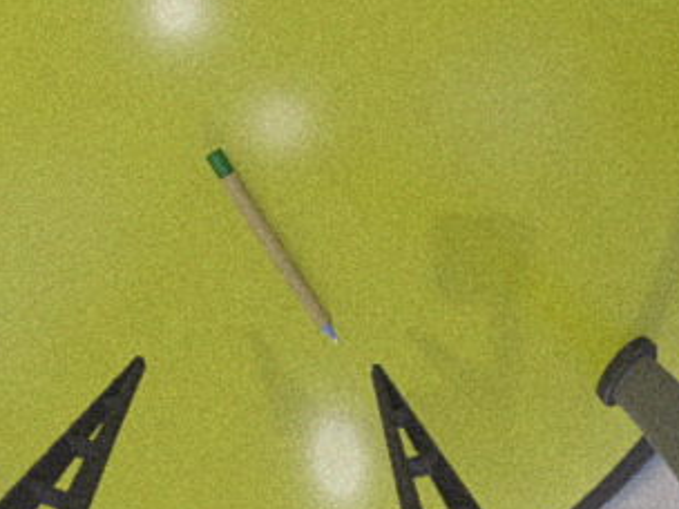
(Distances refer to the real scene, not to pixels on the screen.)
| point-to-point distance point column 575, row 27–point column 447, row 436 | 35.7 centimetres |
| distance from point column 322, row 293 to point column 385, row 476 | 24 centimetres |
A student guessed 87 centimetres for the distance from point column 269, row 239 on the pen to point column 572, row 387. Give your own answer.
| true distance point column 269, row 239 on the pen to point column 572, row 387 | 35.8 centimetres |
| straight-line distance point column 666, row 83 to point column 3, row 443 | 76.9 centimetres |
